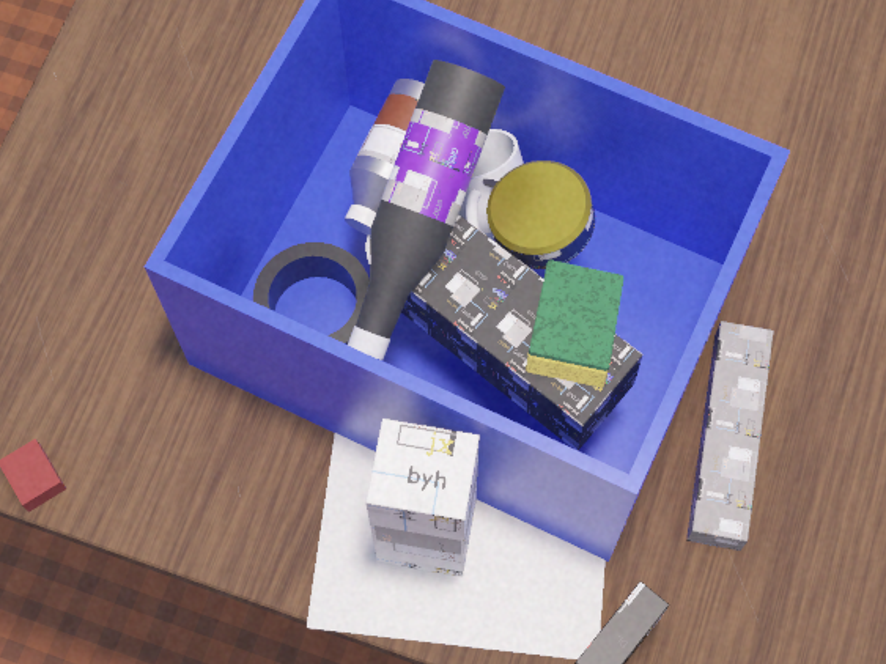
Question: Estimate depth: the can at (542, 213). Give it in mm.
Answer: 1258 millimeters.

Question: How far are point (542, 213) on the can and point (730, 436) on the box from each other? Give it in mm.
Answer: 252 millimeters.

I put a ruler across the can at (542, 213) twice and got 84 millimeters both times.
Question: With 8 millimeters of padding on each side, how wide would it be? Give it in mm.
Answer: 100 millimeters.

